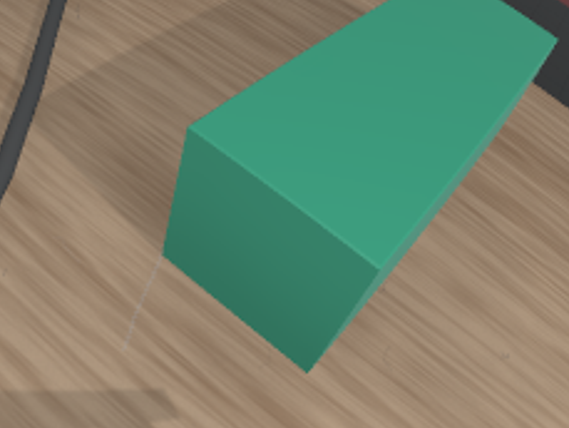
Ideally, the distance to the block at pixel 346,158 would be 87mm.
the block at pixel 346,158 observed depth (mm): 134
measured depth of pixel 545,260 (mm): 202
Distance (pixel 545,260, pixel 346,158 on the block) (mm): 104
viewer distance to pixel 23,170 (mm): 167
